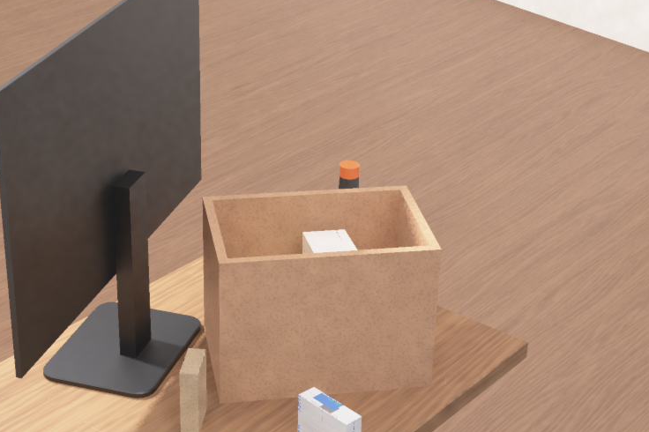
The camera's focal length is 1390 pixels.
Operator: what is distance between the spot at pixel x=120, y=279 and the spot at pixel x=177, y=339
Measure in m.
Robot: 0.15 m.
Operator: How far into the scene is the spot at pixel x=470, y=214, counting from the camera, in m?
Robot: 4.05 m.
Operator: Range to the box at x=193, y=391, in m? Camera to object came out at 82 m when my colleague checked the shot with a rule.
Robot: 82 m can't be right. It looks like about 1.81 m.
